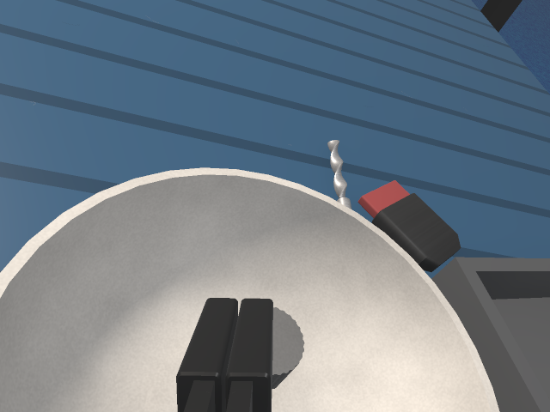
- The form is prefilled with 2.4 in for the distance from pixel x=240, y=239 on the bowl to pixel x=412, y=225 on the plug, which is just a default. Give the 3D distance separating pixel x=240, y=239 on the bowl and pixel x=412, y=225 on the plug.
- ~3.7 in.
